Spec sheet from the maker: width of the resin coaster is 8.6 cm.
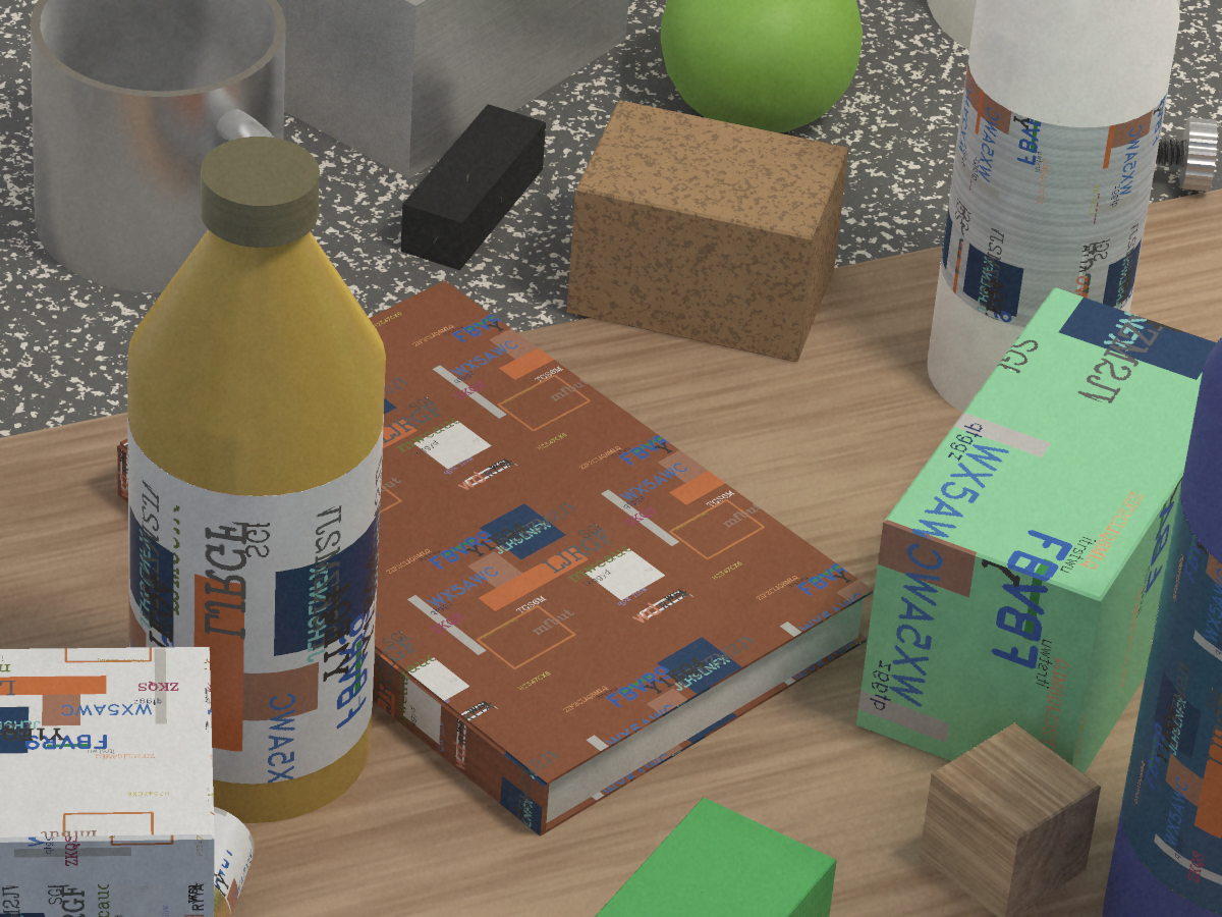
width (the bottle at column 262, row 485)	6.6 cm
